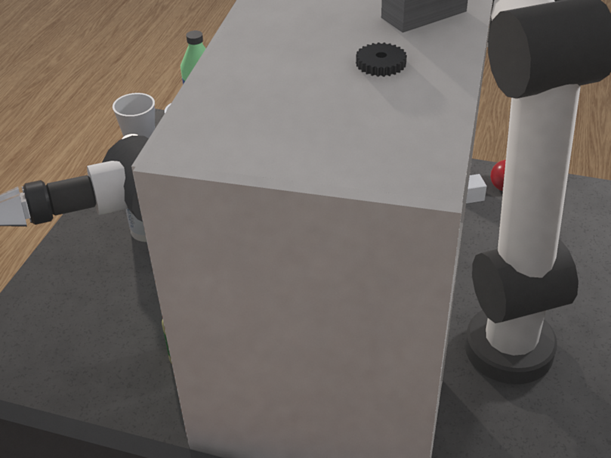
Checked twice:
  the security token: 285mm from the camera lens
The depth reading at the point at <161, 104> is 2944mm.
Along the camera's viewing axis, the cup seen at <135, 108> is 1625mm out.
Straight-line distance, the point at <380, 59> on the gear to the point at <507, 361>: 632mm.
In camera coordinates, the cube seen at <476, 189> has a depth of 1462mm.
